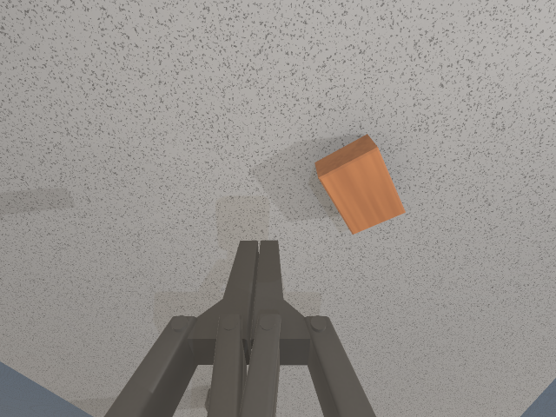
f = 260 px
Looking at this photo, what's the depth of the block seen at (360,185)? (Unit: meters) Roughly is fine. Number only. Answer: 0.16
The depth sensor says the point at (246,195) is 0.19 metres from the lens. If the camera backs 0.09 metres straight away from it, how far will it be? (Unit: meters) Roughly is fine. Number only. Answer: 0.28
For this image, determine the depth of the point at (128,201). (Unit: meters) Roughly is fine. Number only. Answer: 0.2
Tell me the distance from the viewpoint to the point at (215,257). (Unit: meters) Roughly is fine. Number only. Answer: 0.23
